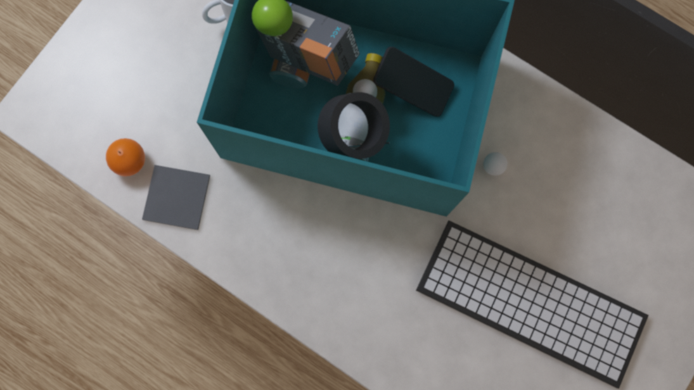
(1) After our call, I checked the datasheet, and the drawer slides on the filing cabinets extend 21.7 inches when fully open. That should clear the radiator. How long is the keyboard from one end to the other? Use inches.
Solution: 14 inches
